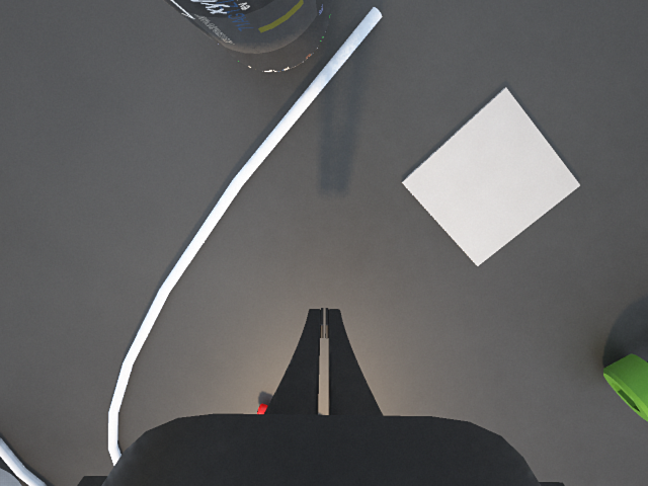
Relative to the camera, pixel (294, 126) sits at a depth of 16.1 cm.
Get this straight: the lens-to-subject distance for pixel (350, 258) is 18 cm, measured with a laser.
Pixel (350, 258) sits 18 cm from the camera.
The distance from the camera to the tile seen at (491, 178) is 16.3 cm.
